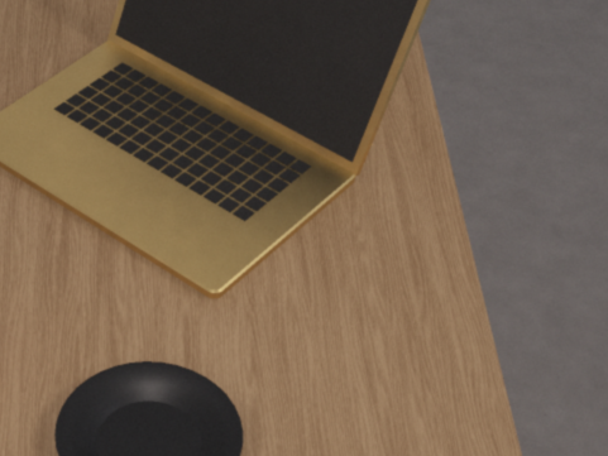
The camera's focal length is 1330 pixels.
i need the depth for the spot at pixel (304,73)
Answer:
1416 millimeters
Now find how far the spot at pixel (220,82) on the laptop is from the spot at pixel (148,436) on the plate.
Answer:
472 millimeters
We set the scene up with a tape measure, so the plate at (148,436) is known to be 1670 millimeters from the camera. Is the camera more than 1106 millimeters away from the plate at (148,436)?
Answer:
Yep
